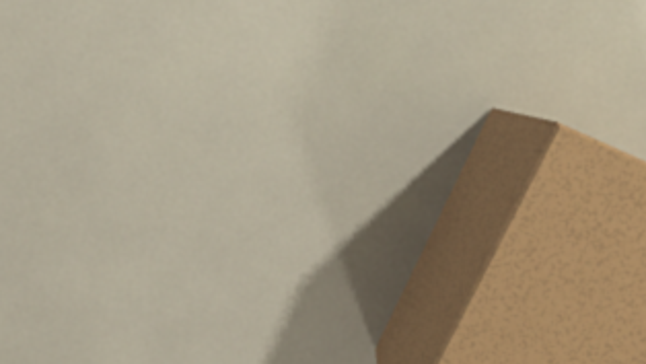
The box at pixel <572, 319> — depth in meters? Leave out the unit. 0.152
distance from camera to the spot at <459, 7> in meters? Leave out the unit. 0.205
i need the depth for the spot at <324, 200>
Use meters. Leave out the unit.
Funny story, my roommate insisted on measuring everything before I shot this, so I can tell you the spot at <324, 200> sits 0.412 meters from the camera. 0.412
